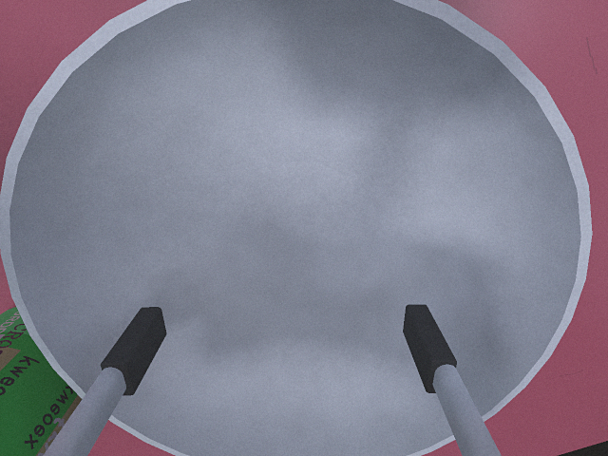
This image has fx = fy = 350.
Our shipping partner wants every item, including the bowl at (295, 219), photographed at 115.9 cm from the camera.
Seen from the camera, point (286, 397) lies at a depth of 16.6 cm.
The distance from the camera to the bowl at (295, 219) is 14.9 cm.
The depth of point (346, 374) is 16.7 cm.
